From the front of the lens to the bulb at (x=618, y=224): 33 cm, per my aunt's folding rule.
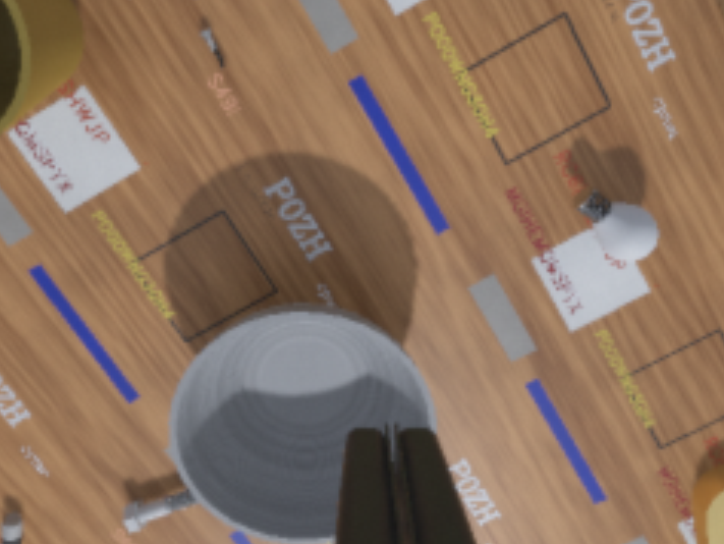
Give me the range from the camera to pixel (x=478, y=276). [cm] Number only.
36.5
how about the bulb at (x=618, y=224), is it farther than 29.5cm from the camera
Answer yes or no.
yes
